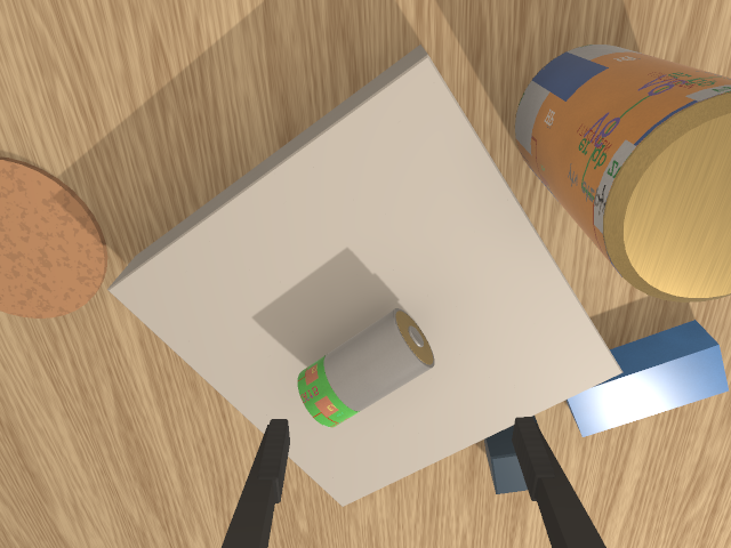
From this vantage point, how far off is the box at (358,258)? 258 mm
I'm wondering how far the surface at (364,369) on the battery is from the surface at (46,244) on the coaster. 188 mm
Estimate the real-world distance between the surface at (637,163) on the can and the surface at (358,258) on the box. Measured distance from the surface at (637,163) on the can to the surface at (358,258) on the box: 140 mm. 140 mm
